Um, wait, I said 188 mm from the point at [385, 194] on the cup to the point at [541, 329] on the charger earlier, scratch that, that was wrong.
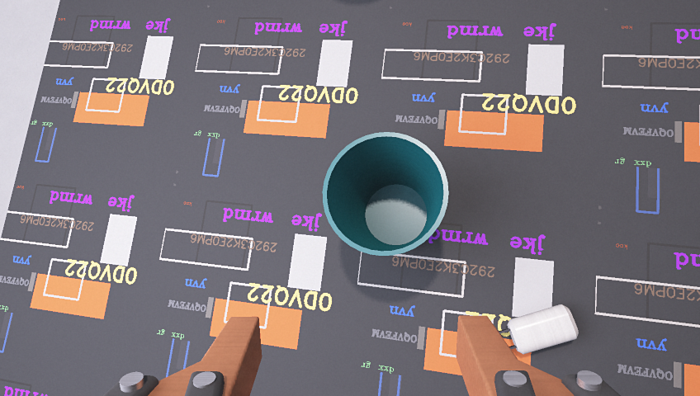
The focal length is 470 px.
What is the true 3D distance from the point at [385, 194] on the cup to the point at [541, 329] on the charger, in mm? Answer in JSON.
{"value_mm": 157}
